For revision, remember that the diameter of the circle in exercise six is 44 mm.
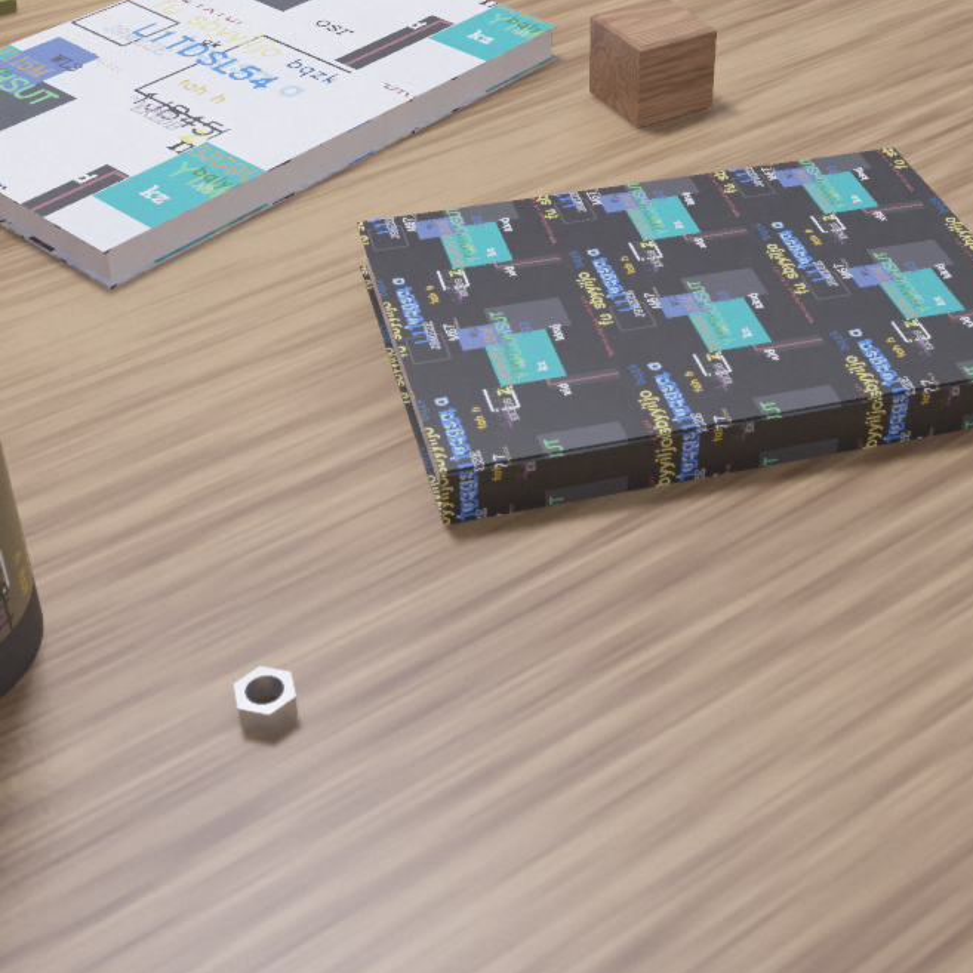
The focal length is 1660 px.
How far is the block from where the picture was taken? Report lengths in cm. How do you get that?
Physical span: about 4.6 cm
Edges: (590, 62), (714, 62)
Span in pixels = 714 - 590 = 124 px
Depth = focal length * physical span / span in pixels = 1660 * 4.6 / 124 = 61.6 cm
